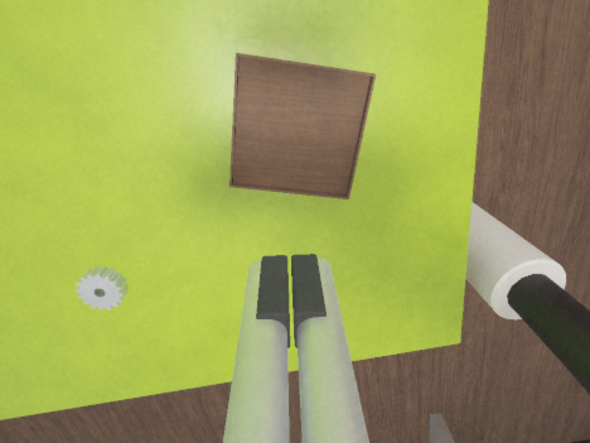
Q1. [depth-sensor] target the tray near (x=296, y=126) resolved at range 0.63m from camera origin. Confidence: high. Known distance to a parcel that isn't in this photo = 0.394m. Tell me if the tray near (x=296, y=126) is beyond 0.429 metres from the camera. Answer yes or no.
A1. yes

